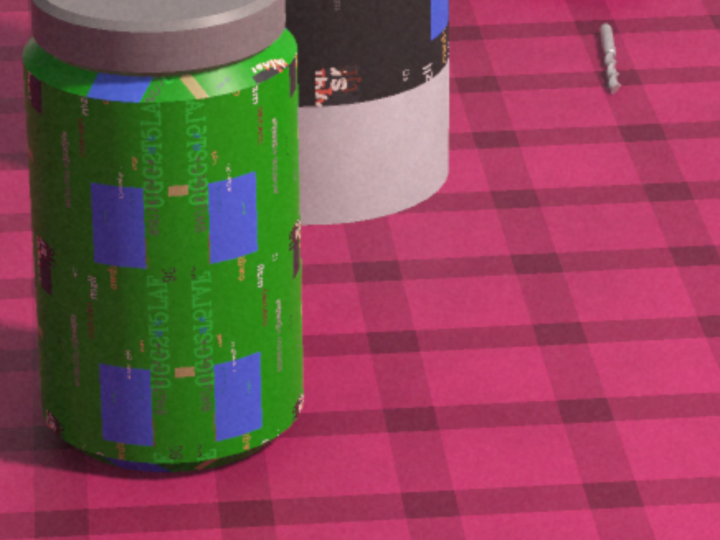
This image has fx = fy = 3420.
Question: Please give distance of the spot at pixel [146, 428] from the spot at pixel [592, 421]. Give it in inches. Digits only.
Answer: 5

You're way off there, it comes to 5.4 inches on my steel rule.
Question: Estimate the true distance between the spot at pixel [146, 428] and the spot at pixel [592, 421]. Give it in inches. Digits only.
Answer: 5.4

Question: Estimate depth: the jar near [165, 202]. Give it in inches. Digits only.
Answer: 37.7

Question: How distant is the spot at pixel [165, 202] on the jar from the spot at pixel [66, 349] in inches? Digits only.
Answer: 2.4

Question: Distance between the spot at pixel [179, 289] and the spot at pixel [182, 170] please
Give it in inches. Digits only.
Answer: 1.4

